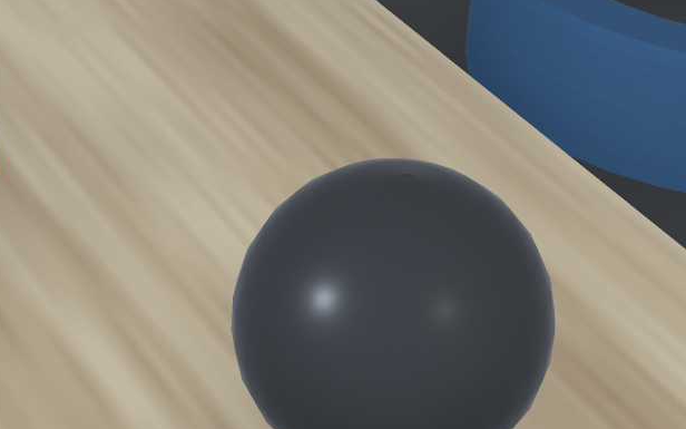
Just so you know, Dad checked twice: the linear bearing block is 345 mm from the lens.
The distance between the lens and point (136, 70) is 328 mm.
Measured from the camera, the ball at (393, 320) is 214 mm away.
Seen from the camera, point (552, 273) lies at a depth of 281 mm.
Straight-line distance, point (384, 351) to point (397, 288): 7 mm.
